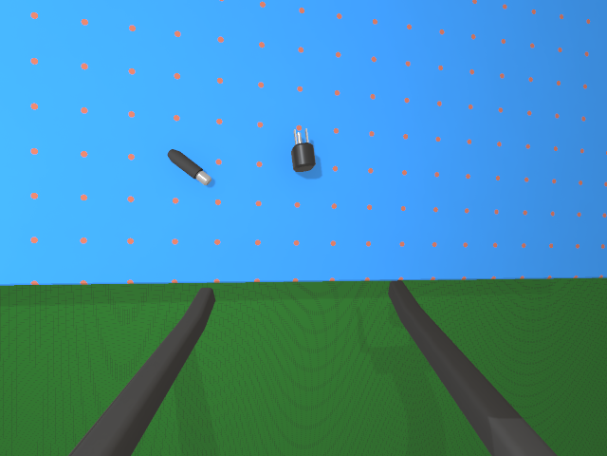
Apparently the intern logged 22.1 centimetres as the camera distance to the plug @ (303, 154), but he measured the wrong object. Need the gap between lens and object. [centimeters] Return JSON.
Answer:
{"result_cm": 27.4}
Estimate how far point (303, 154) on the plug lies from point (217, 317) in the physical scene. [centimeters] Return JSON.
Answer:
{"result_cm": 99.9}
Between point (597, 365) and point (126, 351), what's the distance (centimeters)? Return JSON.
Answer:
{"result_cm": 233.6}
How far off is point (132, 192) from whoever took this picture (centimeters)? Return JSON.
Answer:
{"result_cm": 28.2}
